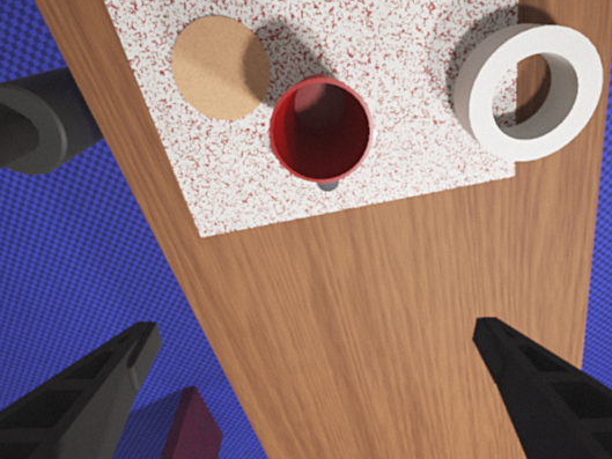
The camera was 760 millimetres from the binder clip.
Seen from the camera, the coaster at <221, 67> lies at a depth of 395 millimetres.
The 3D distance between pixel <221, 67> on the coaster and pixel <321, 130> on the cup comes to 111 millimetres.
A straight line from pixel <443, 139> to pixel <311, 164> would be 163 millimetres long.
